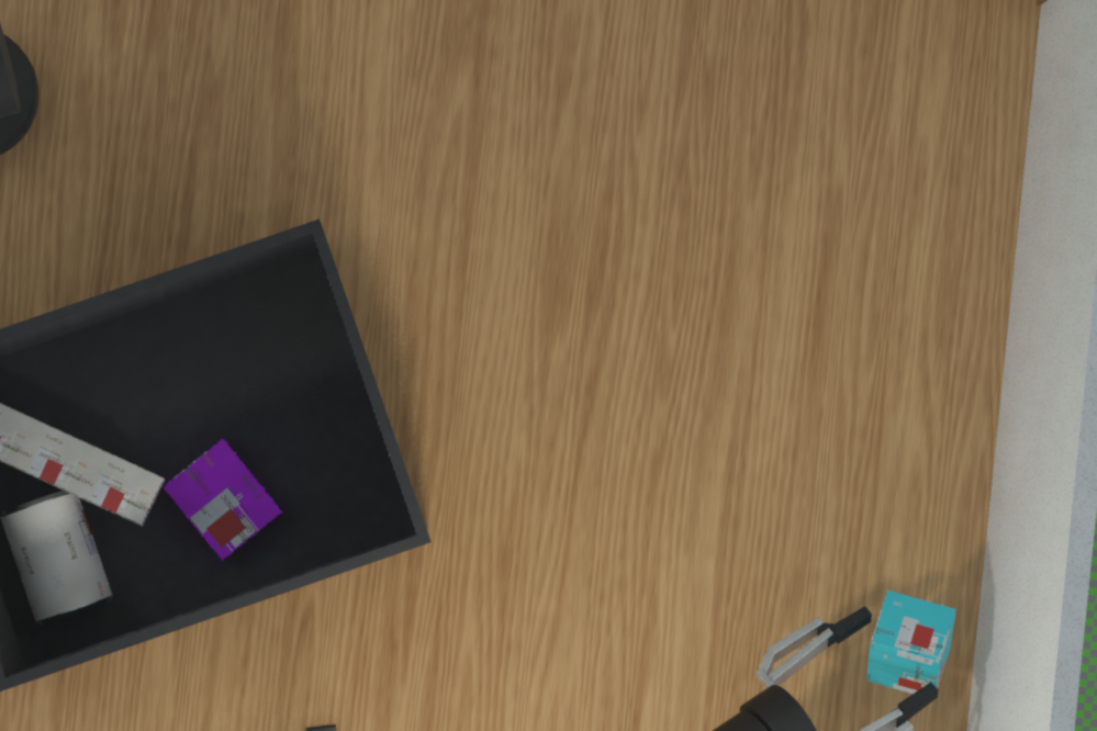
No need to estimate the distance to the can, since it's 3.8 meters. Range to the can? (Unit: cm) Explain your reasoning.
Distance from the camera ≈ 380.0 cm (from the question)
So the depth is 380.0 cm.
